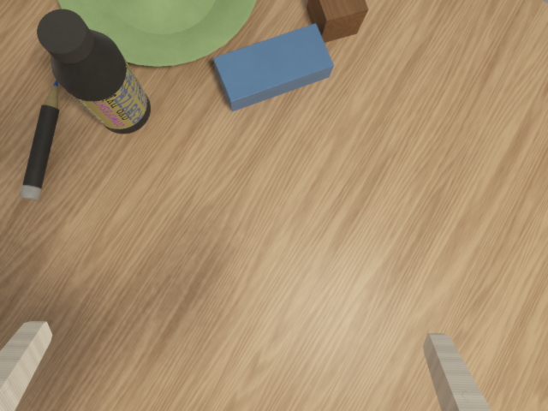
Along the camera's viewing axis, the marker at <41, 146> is 36.7 cm out.
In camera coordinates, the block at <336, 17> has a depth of 37.3 cm.
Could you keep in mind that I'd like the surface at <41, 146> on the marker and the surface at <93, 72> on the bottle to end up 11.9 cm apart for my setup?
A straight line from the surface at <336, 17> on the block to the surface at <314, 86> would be 6.5 cm long.
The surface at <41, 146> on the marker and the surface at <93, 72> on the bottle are 12.3 cm apart.
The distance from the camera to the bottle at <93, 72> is 28.4 cm.
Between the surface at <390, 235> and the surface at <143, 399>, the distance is 26.4 cm.
